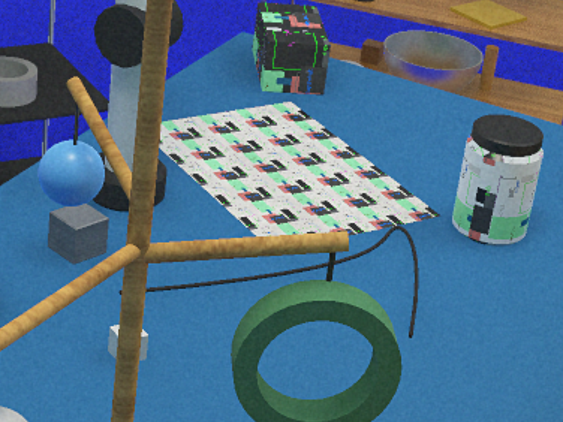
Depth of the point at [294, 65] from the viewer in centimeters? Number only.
185.4
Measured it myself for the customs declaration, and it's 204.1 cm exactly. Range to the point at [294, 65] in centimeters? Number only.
204.1
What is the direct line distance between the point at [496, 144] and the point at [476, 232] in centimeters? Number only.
11
